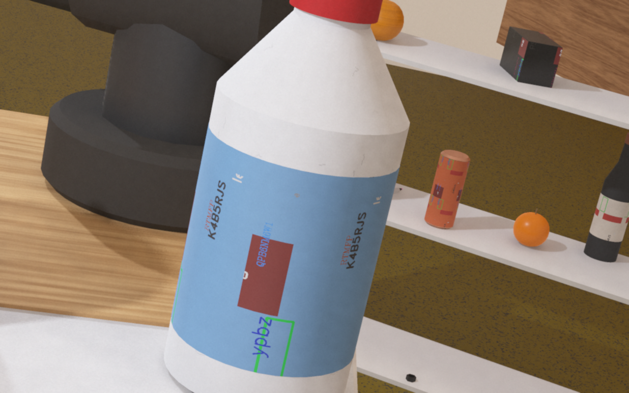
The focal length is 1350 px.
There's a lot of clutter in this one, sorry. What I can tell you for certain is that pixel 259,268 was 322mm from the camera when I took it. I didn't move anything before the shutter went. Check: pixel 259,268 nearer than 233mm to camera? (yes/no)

No

